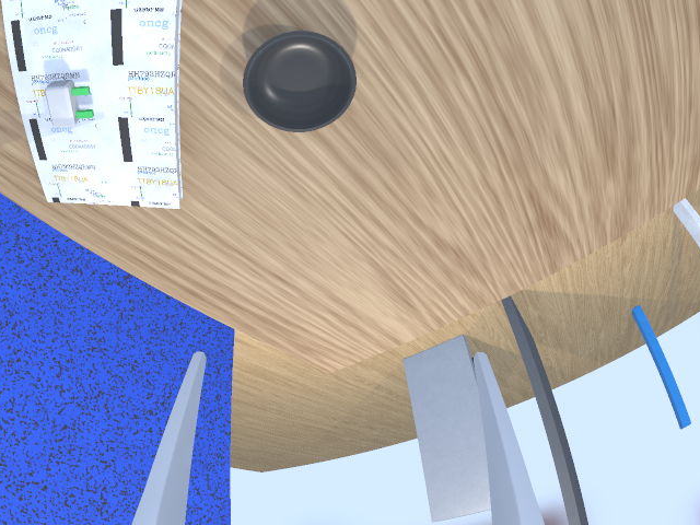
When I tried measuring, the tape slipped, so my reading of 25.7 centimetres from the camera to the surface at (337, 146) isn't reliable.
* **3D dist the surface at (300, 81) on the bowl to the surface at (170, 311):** 73.1 centimetres.
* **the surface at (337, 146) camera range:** 34.3 centimetres.
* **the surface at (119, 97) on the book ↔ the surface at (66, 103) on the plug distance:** 4.7 centimetres.
